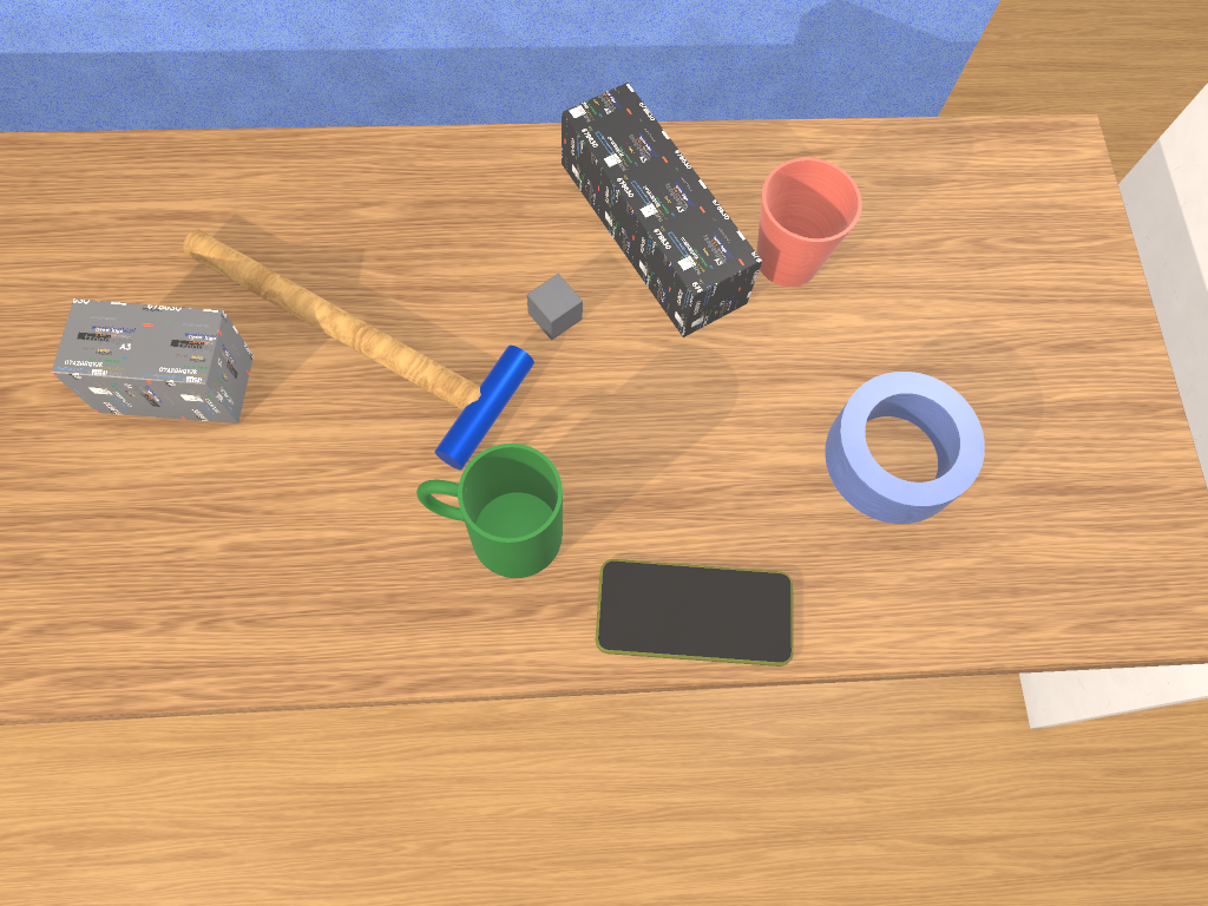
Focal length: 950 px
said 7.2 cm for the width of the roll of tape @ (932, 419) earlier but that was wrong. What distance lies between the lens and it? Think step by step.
Physical size ≈ 12.4 cm
Endpoints: (849, 502), (958, 392)
Size in the image = sqrt((958 - 849)^2 + (502 - 392)^2) = 155 px
Depth = focal length * physical size / size in the image = 950 * 12.4 / 155 = 76.0 cm
